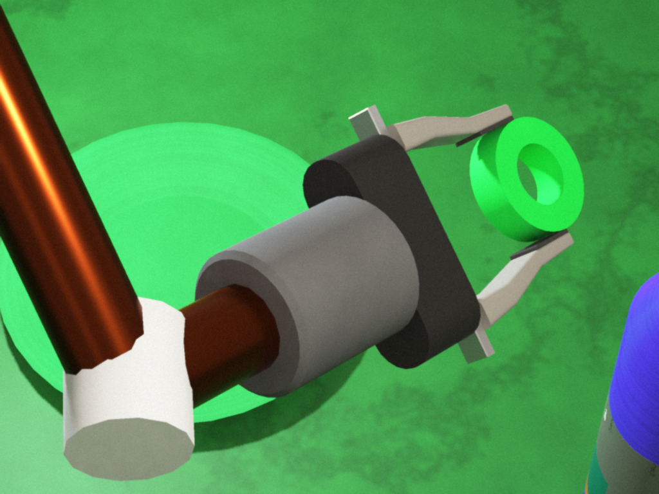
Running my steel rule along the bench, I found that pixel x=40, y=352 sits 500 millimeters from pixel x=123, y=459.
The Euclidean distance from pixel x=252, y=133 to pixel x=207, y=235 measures 82 millimeters.
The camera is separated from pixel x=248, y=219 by 1361 millimeters.
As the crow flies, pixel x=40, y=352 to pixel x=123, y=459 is 500 millimeters.
